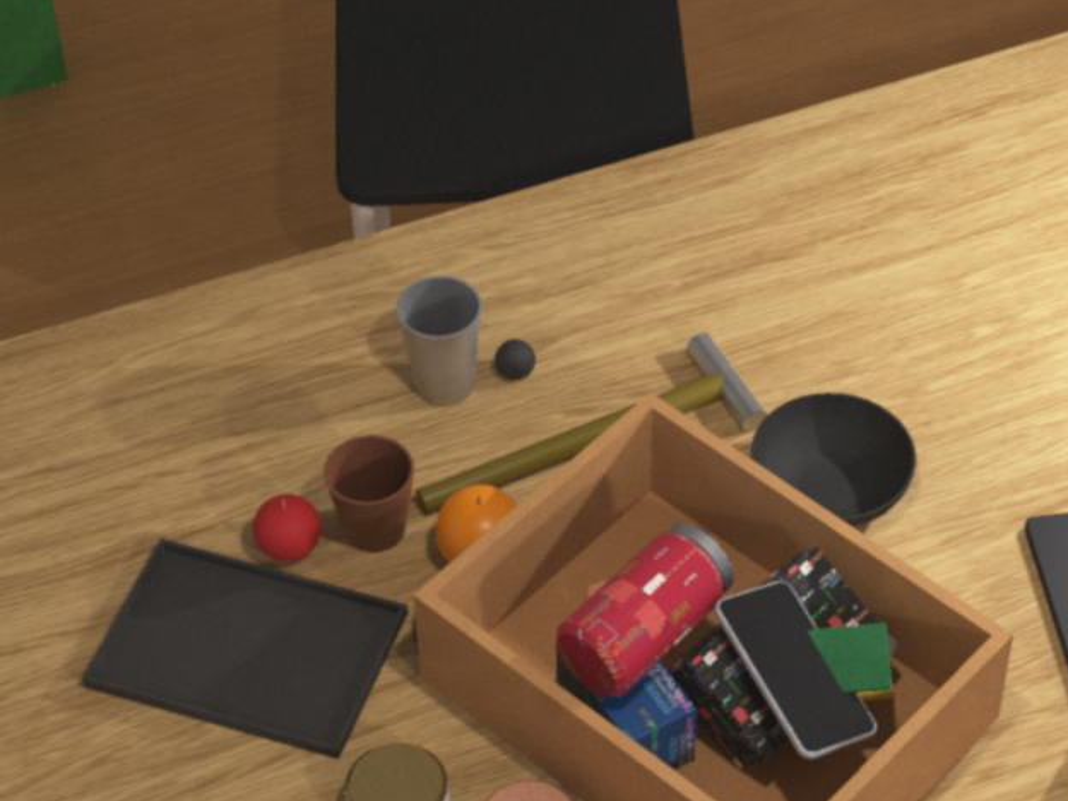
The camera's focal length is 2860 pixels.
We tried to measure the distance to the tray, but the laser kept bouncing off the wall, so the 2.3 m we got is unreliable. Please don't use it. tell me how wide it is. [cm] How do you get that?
Distance from the camera ≈ 248.9 cm
Endpoints: (119, 610), (373, 682)
Span in the image = sqrt((373 - 119)^2 + (682 - 610)^2) = 264 px
True span = distance from the camera * span in the image / focal length = 248.9 * 264 / 2860 = 23.0 cm
